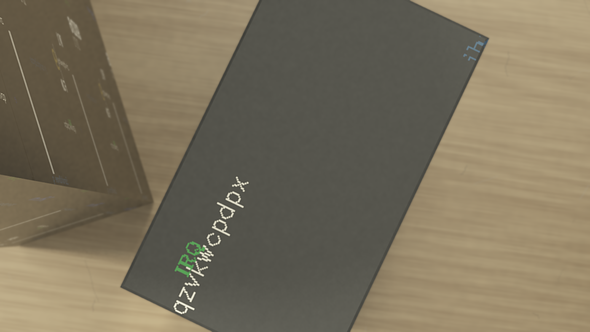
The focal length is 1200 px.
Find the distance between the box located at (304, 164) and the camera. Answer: 29.7 centimetres
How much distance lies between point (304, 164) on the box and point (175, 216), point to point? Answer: 3.4 centimetres
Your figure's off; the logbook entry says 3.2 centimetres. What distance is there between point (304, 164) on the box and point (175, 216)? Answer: 3.2 centimetres
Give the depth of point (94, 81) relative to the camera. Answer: 38.4 centimetres
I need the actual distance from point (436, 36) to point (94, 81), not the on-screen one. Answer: 14.3 centimetres
